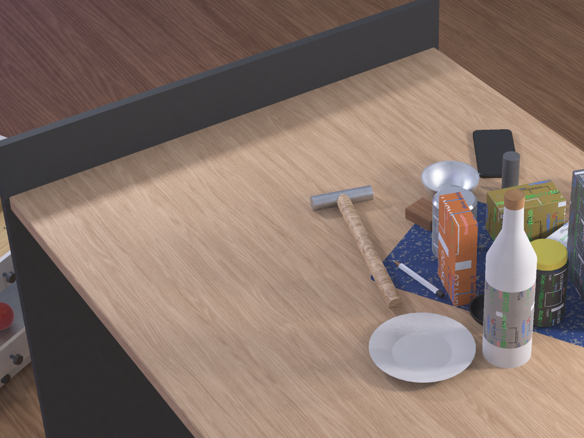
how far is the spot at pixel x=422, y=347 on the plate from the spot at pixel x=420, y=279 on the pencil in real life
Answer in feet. 0.5 ft
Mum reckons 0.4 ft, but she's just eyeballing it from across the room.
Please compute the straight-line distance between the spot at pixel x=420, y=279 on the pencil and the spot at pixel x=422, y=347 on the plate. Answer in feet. 0.5 ft
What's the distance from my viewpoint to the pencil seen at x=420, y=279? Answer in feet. 8.4 ft
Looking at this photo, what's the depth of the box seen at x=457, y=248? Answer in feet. 8 ft
